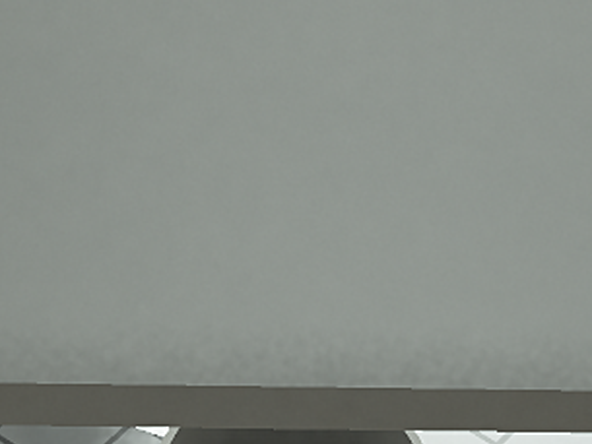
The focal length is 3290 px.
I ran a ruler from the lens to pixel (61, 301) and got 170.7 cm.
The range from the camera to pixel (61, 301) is 170.7 cm.
